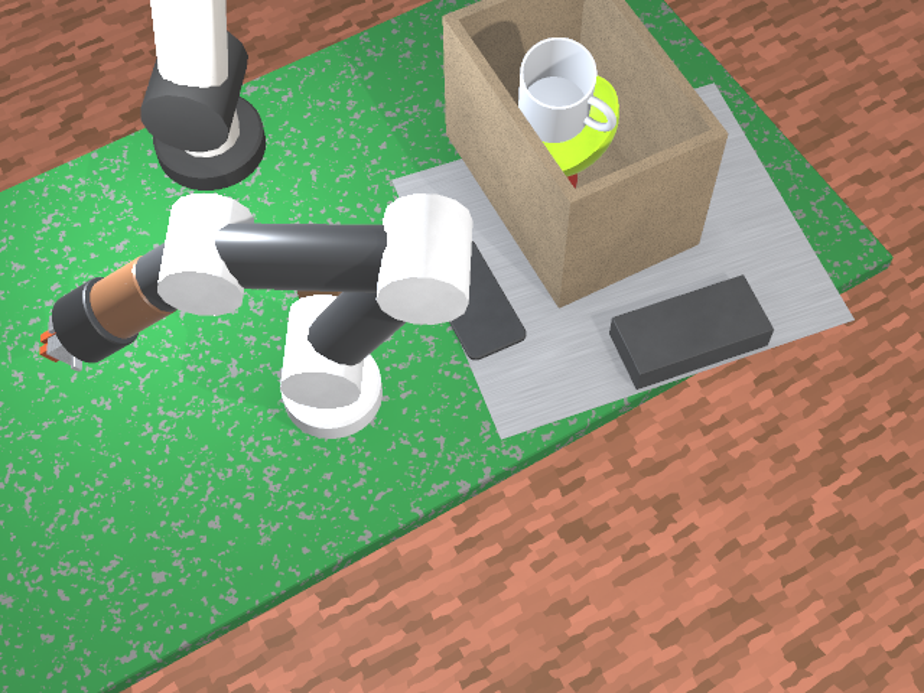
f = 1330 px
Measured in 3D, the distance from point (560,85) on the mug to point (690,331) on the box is 0.33 meters.
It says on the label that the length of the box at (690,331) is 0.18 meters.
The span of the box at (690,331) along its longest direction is 0.18 meters.
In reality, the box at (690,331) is 0.09 meters wide.
